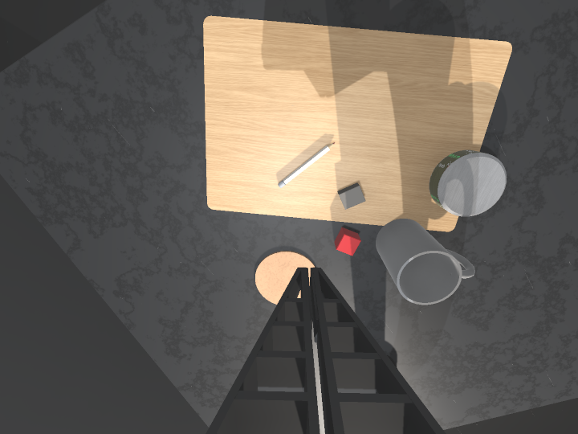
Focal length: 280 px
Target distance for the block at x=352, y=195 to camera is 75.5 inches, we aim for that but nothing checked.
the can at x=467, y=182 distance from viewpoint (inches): 14
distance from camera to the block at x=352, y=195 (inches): 15.2
